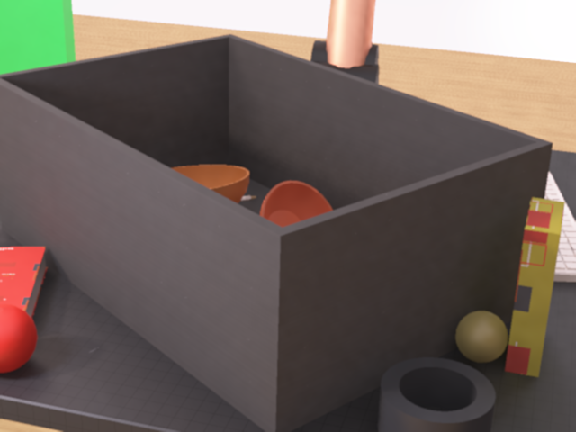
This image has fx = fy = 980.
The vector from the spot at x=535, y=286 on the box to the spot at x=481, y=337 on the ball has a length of 8.2cm.
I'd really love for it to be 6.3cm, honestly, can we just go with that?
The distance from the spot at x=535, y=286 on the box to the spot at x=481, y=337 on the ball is 8.2cm.
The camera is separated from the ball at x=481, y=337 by 106cm.
